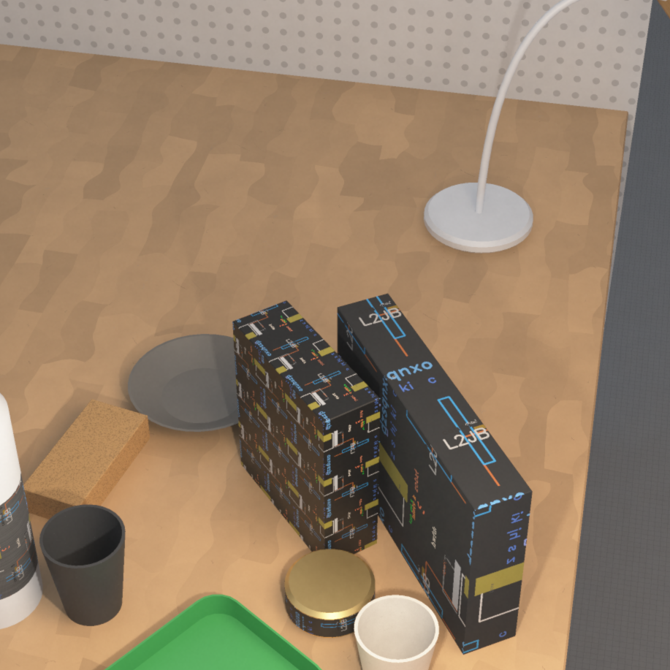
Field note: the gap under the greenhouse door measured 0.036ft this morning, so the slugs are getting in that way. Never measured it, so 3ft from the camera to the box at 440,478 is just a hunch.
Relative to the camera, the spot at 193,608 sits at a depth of 4.6ft.
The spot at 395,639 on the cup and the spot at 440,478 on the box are 0.5ft apart.
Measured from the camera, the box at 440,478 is 4.3ft away.
